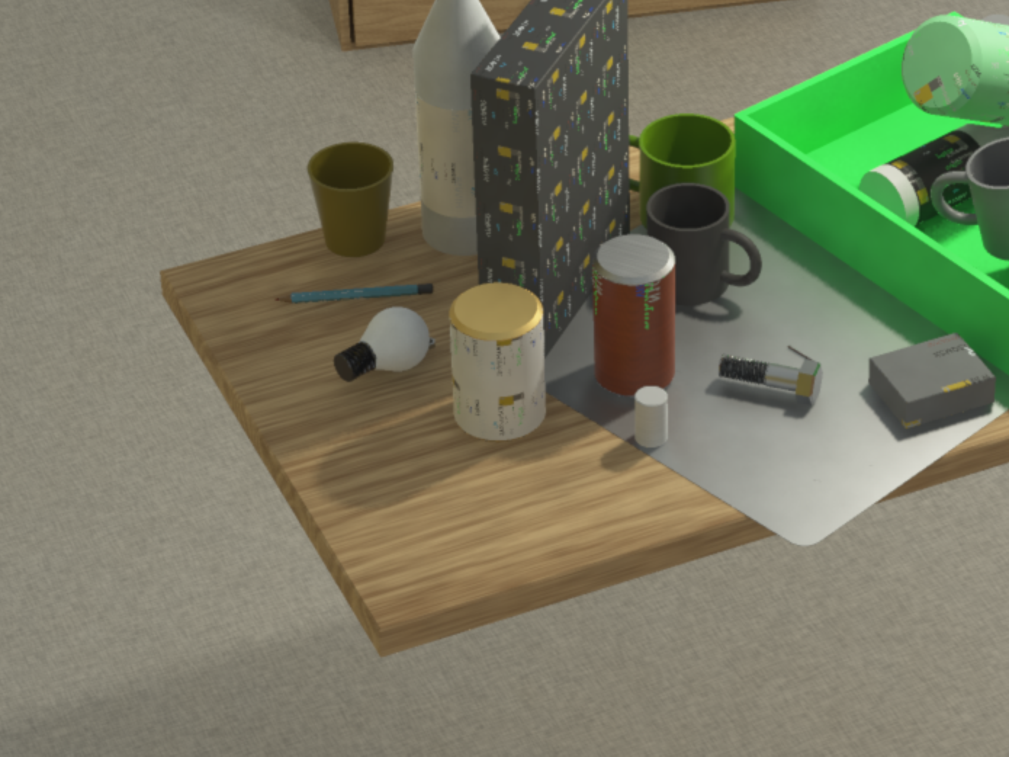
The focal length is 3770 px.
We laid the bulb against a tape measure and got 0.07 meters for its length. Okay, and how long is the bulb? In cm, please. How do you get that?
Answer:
Real size = 7.0 cm (given)
There's nothing to calculate: the length is 7.0 cm.
